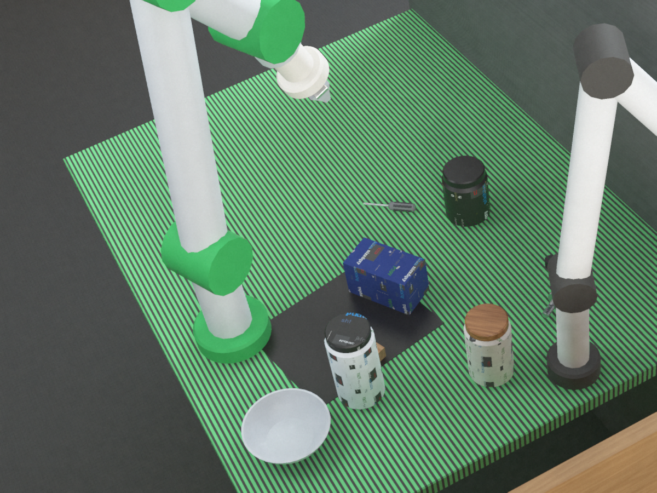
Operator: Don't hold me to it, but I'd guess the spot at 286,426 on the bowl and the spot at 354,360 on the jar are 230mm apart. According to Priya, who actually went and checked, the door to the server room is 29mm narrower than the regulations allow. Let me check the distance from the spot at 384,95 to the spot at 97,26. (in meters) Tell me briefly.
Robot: About 1.95 meters apart.
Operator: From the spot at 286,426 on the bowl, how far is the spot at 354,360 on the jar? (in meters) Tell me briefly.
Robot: Around 0.17 meters.
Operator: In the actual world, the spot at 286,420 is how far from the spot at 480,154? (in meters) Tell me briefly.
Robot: Roughly 0.66 meters.
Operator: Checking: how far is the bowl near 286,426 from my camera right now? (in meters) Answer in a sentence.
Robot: It's about 1.75 meters away.
